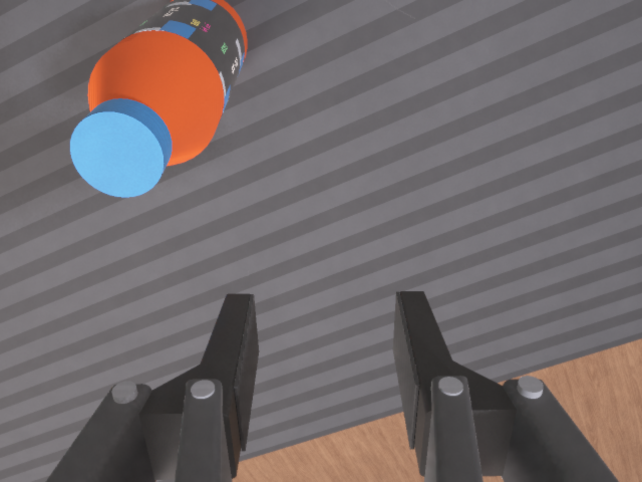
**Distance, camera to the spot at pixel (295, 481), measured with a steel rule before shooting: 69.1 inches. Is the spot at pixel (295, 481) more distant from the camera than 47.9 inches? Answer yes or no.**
Yes

